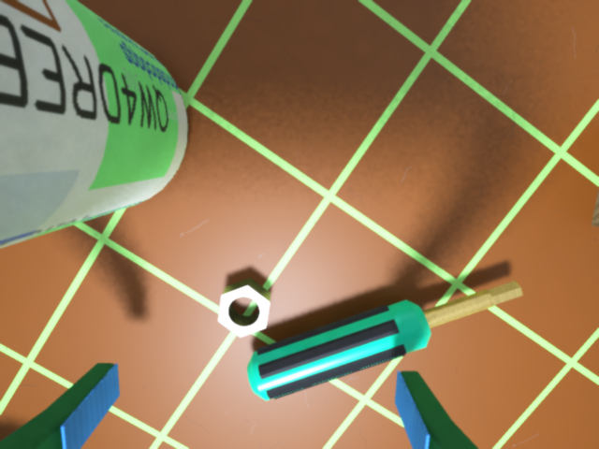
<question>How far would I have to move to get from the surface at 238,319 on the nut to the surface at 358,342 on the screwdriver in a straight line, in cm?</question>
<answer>4</answer>
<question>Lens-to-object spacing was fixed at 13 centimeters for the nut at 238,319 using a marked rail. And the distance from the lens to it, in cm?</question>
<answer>13</answer>
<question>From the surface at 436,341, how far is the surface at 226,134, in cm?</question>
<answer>11</answer>
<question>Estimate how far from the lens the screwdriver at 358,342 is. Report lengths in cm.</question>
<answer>12</answer>
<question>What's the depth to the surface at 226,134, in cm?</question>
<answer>12</answer>
